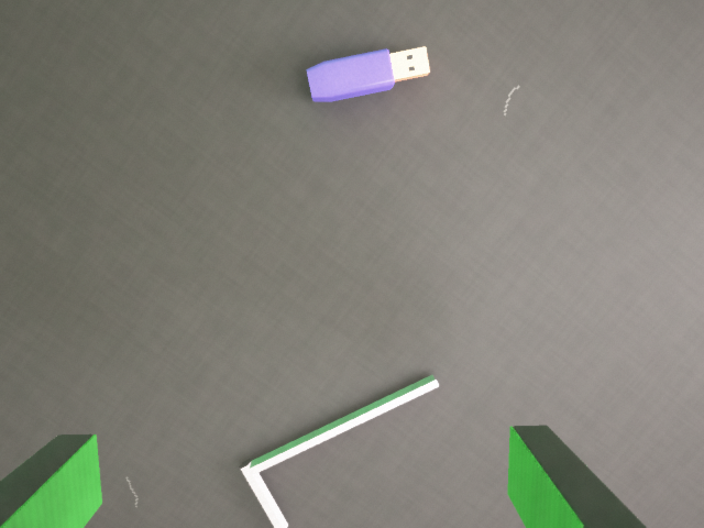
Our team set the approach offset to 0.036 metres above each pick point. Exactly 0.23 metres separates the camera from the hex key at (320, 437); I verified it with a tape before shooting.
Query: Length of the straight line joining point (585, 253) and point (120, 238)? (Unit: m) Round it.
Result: 0.2 metres
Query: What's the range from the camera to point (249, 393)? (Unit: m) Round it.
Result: It's 0.23 metres away.
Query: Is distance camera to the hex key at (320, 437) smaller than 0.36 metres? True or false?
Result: True.
